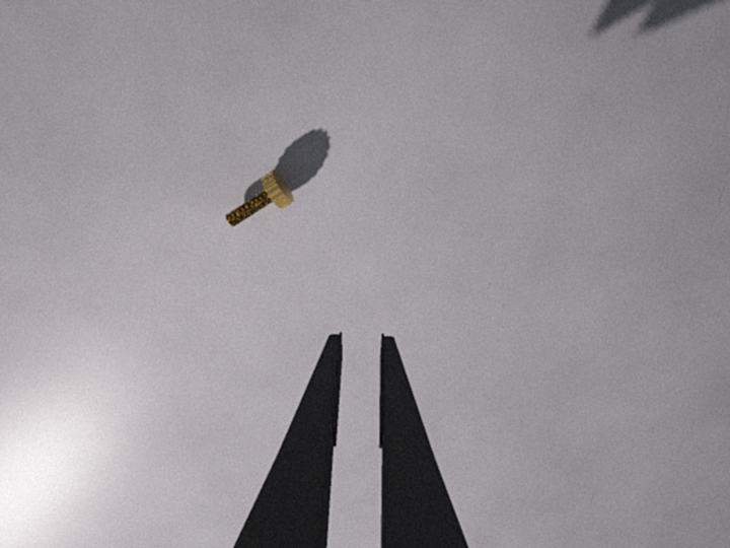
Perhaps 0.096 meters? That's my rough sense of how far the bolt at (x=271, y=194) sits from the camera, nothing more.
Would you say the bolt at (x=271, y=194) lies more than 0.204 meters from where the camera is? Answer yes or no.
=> no
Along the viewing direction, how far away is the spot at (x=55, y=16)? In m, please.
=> 0.166
